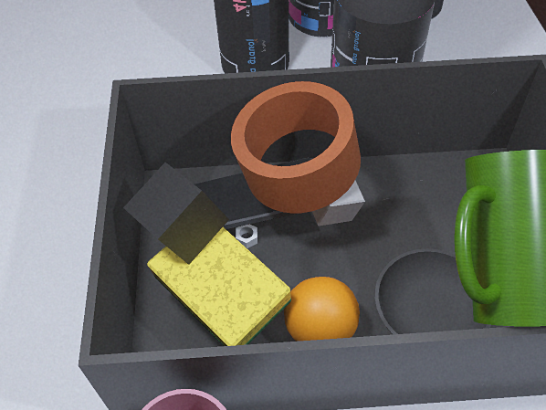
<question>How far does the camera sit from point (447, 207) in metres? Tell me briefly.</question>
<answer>About 0.62 meters.</answer>
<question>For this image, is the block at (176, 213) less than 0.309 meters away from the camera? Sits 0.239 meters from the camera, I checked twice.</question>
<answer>yes</answer>
